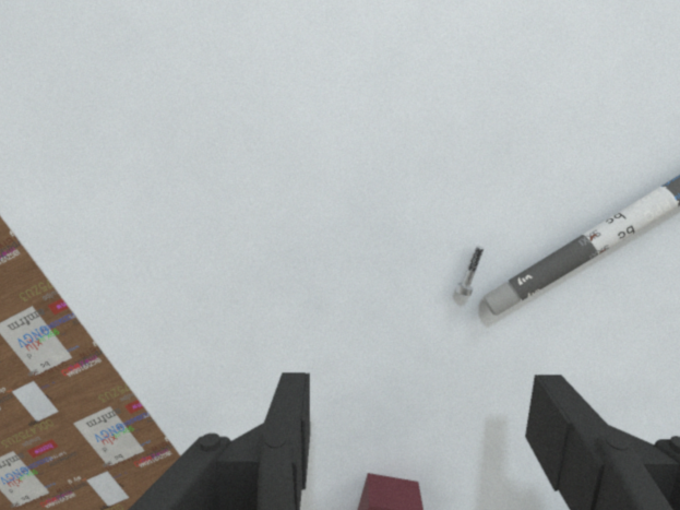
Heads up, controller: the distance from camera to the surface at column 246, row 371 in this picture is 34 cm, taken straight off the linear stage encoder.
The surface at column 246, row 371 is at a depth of 34 cm.
